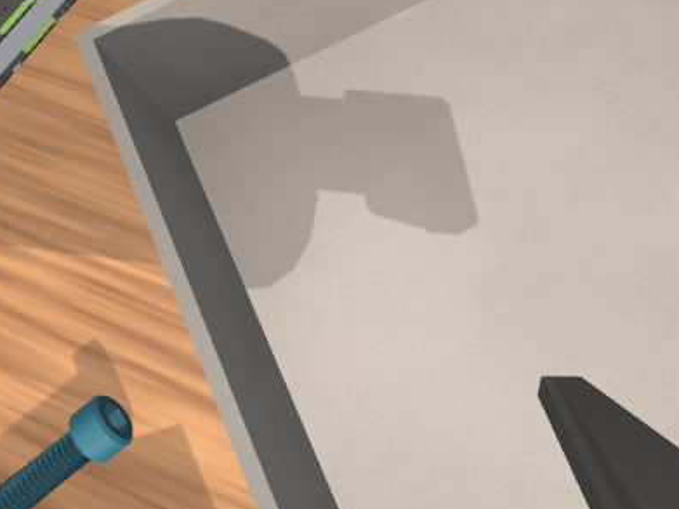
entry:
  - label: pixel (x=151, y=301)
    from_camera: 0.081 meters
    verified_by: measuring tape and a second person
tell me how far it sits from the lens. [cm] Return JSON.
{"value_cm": 8.1}
